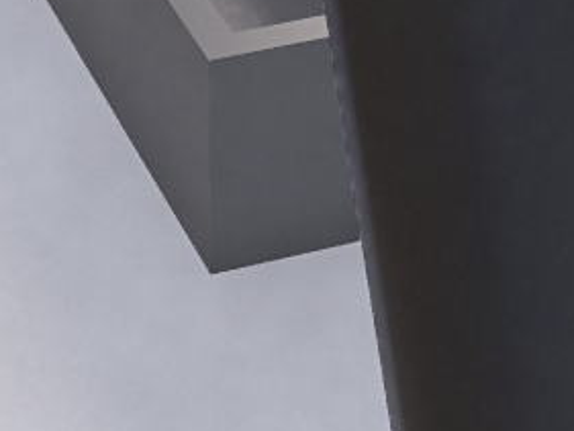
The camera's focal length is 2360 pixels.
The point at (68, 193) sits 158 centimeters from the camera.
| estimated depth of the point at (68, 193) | 158 centimeters |
